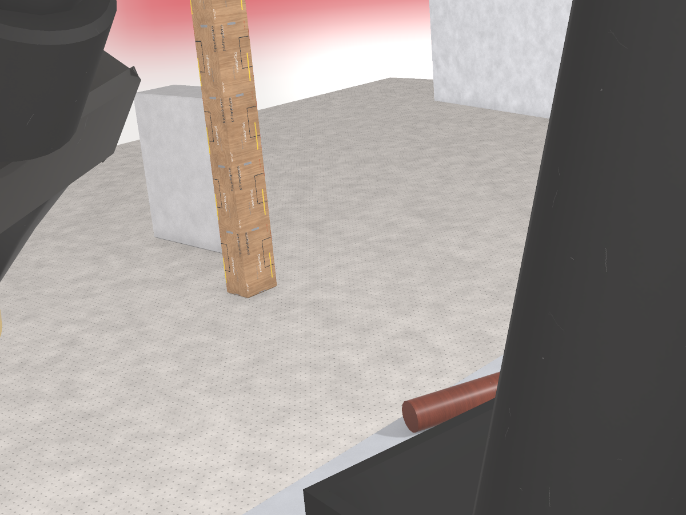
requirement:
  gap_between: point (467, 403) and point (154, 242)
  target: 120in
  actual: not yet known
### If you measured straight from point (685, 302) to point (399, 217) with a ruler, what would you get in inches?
Approximately 130.1in.

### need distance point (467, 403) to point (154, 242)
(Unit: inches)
approx 109.1in

